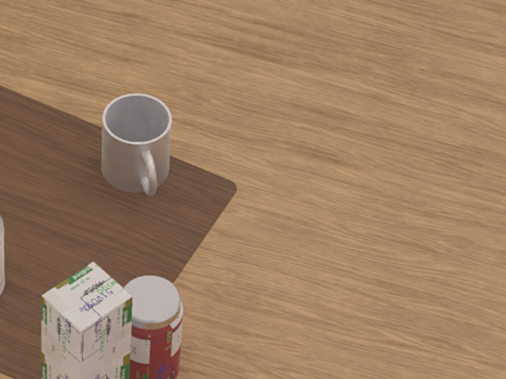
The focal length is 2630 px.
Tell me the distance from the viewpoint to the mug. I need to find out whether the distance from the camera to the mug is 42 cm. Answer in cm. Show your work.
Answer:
Physical span ≈ 11.7 cm
Endpoints: (134, 192), (138, 94)
Span in pixels = √((138 − 134)² + (192 − 94)²) = 98 px
Distance = focal length × physical span ÷ span in pixels = 2630 × 11.7 ÷ 98 = 314.0 cm
